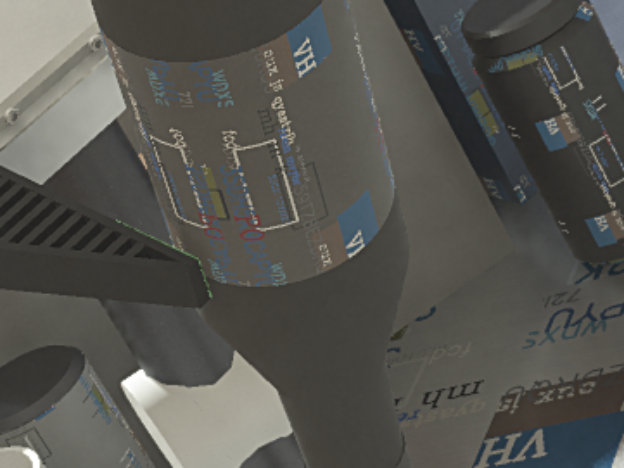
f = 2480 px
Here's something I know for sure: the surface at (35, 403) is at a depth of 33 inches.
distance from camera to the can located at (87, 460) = 33.4 inches
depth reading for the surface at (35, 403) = 33 inches
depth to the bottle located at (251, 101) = 16.9 inches
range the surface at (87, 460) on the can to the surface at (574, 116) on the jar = 8.3 inches
